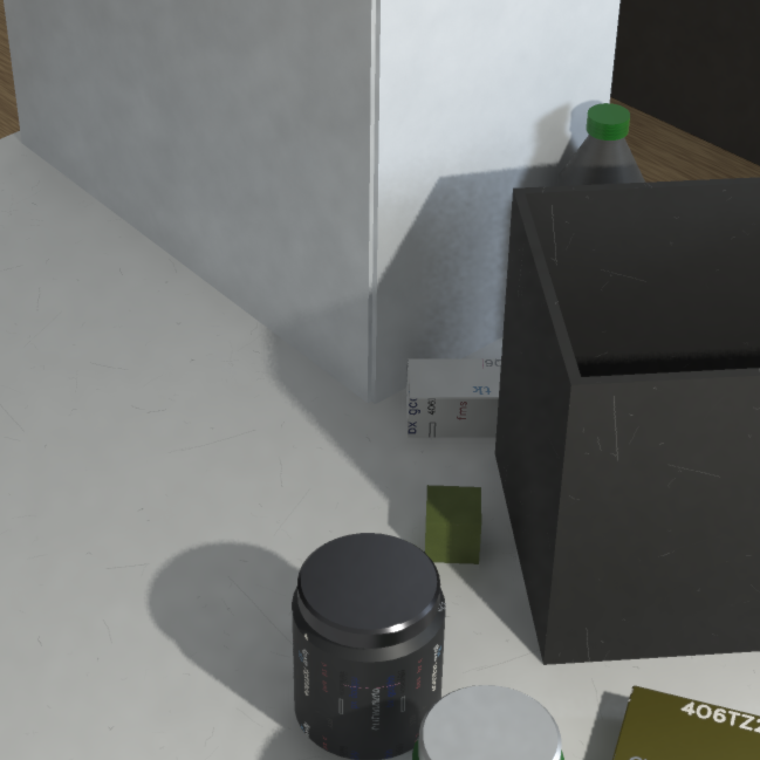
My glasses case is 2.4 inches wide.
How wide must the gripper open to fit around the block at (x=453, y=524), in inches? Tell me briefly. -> roughly 1.4 inches
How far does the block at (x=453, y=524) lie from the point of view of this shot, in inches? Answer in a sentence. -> The camera is 45 inches from the block at (x=453, y=524).
